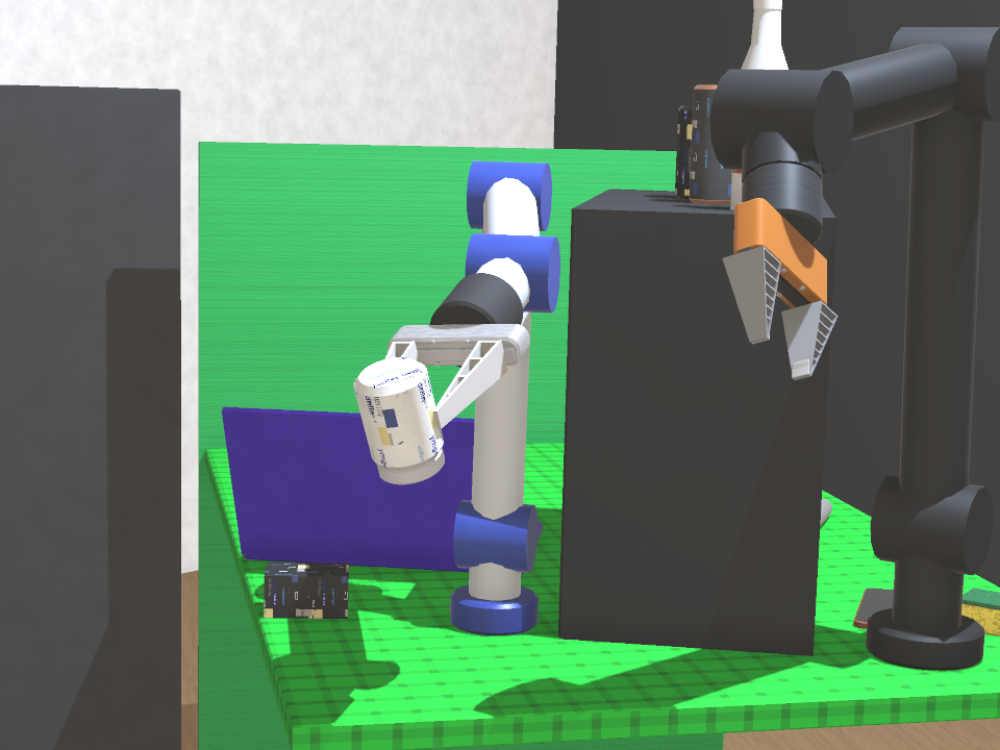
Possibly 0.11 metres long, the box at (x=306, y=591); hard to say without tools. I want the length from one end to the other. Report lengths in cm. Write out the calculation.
Depth ≈ 201.4 cm
Edge pixels: (265, 590), (348, 590)
Size in pixels = 348 - 265 = 83 px
Focal length ≈ 1810 px
True size = depth * size in pixels / focal length = 201.4 * 83 / 1810 = 9.2 cm
